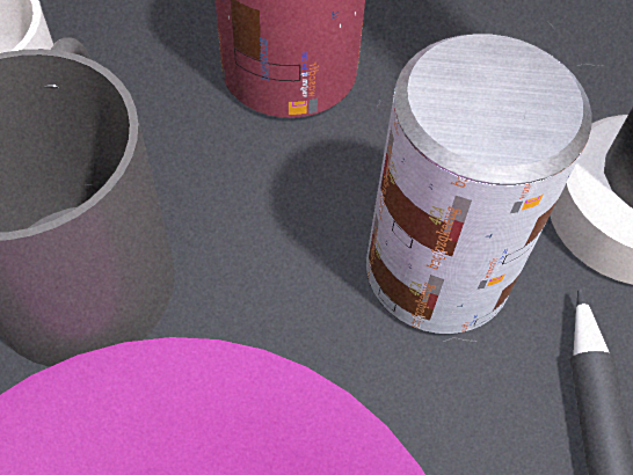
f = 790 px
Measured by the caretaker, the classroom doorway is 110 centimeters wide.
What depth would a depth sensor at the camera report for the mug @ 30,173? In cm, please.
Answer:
I'd say 34.2 centimeters.
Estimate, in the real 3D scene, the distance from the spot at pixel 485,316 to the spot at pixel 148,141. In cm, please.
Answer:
It's about 18.9 centimeters.
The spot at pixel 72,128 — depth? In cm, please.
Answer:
I'd say 32.3 centimeters.
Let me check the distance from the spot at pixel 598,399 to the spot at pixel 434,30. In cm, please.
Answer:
approx 22.8 centimeters
